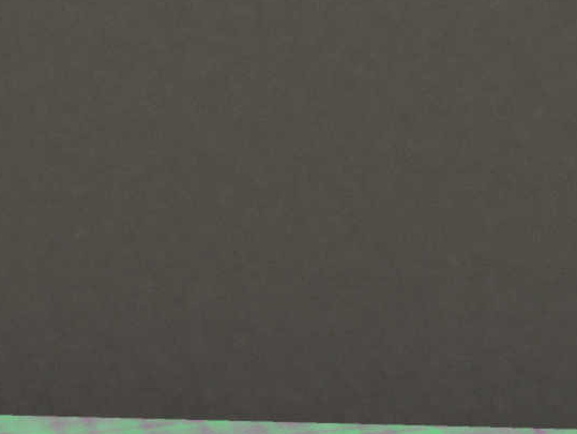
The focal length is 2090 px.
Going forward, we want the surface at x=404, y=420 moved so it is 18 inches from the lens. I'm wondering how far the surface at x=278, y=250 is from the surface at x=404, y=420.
1.9 inches

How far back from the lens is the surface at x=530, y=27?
17.3 inches

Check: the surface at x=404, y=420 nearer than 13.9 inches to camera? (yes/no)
no

